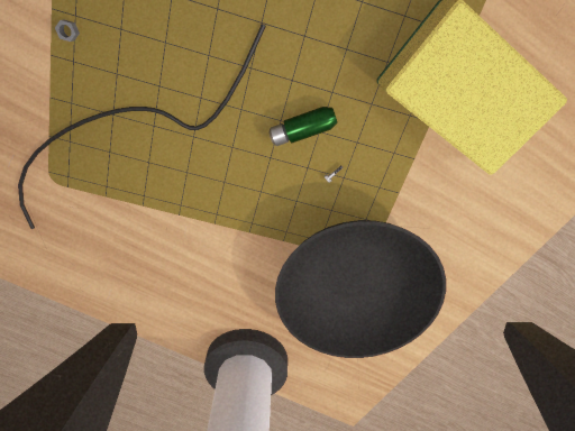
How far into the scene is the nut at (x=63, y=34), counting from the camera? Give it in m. 0.306m
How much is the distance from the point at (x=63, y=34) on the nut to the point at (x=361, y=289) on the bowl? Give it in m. 0.33m
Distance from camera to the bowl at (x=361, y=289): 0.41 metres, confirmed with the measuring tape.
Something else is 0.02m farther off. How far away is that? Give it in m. 0.43m
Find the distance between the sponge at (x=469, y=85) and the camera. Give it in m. 0.285m
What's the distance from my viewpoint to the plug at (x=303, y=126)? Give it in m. 0.32m
